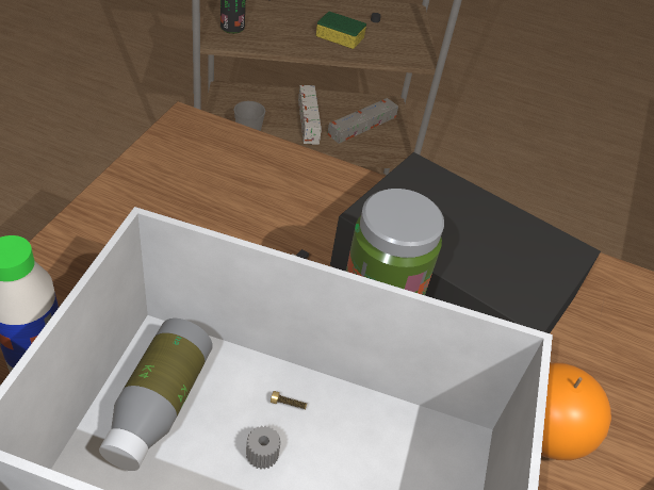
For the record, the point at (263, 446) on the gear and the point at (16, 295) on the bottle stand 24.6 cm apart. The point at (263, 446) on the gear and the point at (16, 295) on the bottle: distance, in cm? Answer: 24.6
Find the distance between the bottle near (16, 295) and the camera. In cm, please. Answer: 58.5
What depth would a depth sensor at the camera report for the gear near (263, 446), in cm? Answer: 62.1
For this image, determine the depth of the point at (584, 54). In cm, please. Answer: 344.1
